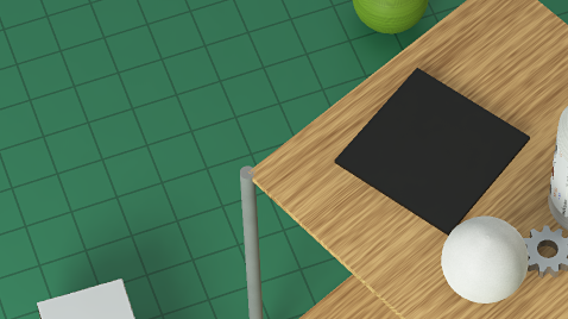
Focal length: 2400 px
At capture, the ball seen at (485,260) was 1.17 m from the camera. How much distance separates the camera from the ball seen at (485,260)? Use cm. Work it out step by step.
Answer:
Distance = 117.0 cm, as given
No estimate is needed, so the answer is 117.0 cm.
